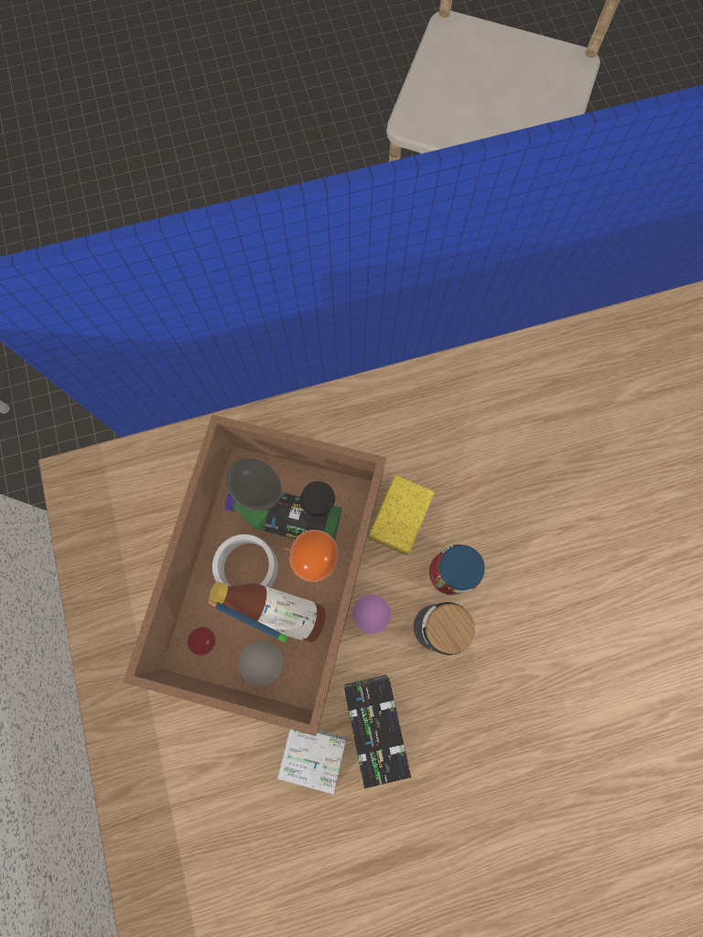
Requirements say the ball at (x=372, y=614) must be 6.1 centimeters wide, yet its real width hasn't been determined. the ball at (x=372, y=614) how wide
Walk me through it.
Distance ≈ 86.7 cm
Edge pixels: (358, 627), (385, 600)
Size in pixels = √((385 − 358)² + (627 − 600)²) = 38 px
Focal length ≈ 600 px
Real size = distance × size in pixels ÷ focal length = 86.7 × 38 ÷ 600 = 5.5 cm
